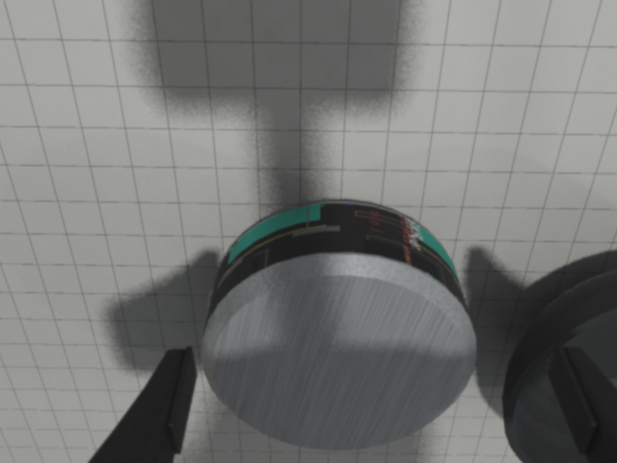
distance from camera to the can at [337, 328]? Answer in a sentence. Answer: In camera coordinates, the can at [337, 328] has a depth of 17 cm.
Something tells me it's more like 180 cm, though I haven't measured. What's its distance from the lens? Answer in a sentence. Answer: The camera is separated from the can at [337, 328] by 17 cm.
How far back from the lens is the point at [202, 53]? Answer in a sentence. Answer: Seen from the camera, the point at [202, 53] lies at a depth of 16 cm.
